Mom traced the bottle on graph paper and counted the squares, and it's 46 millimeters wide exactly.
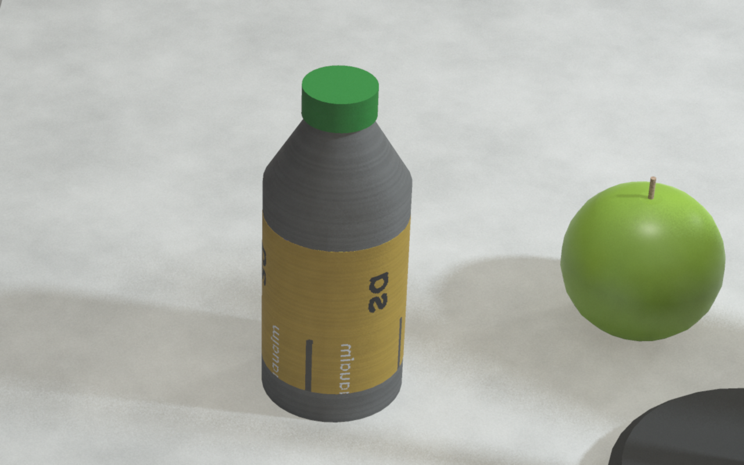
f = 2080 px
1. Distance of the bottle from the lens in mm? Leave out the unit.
637
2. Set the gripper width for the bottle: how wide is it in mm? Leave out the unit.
46
